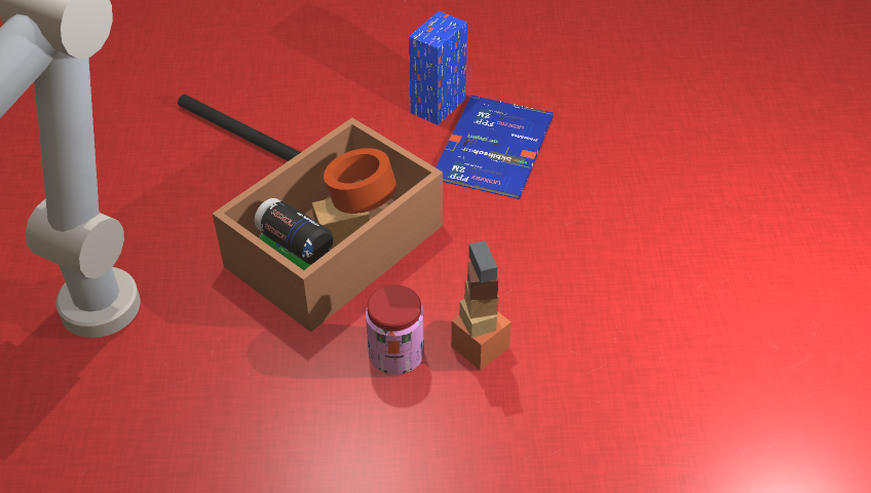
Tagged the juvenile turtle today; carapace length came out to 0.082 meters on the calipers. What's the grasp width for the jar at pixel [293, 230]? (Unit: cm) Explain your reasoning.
Distance: about 159.5 cm
Endpoints: (282, 247), (304, 213)
Span in the image = sqrt((304 - 282)^2 + (247 - 213)^2) = 40 px
Focal length: about 1060 px
Real span = distance * span in the image / focal length = 159.5 * 40 / 1060 = 6.0 cm
